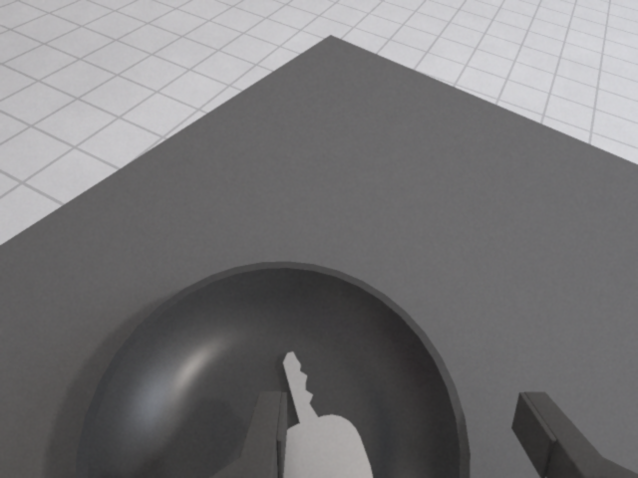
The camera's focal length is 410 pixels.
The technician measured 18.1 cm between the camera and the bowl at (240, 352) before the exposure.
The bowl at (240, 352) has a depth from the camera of 18.1 cm.
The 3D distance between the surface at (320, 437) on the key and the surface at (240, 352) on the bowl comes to 5 cm.
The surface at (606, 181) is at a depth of 28.7 cm.
